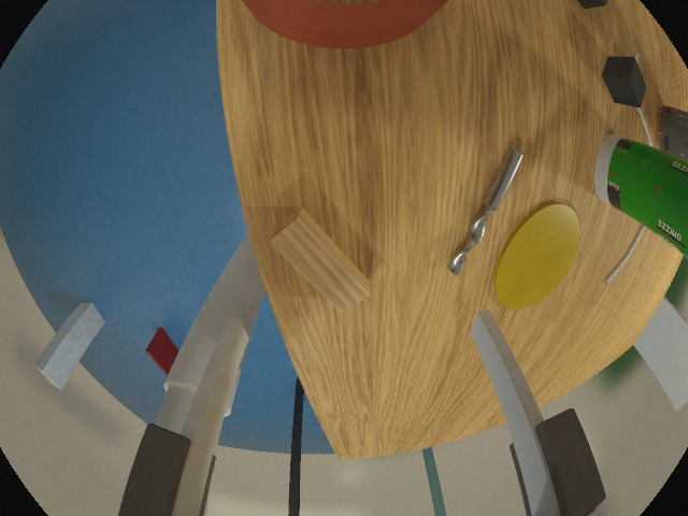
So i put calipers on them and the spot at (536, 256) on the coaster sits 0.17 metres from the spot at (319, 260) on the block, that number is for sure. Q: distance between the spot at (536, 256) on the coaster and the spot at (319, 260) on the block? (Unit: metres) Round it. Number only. 0.17
